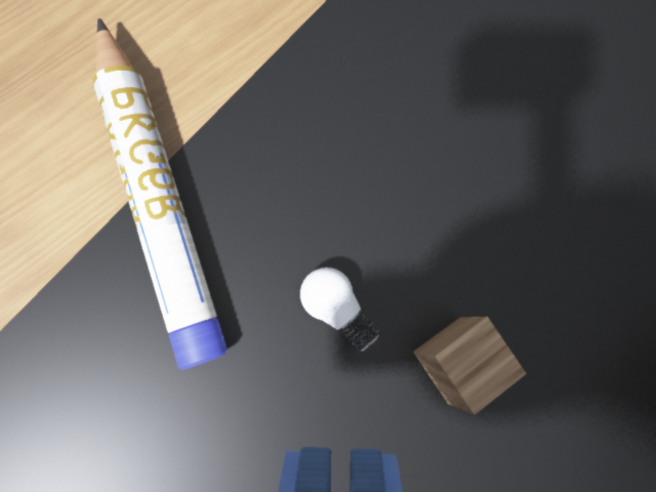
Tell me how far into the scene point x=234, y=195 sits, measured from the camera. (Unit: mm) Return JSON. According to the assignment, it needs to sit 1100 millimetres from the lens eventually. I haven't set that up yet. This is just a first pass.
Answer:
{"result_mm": 196}
